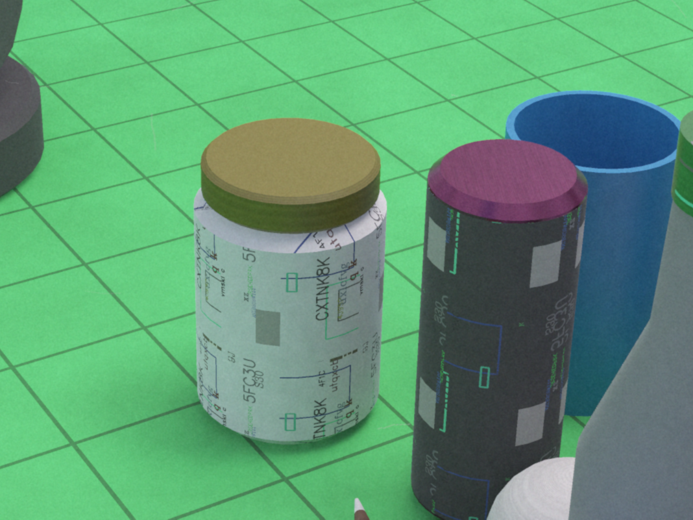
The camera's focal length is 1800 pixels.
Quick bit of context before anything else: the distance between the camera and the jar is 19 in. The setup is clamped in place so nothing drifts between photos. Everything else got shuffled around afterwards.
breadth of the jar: 2.1 in
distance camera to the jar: 19 in
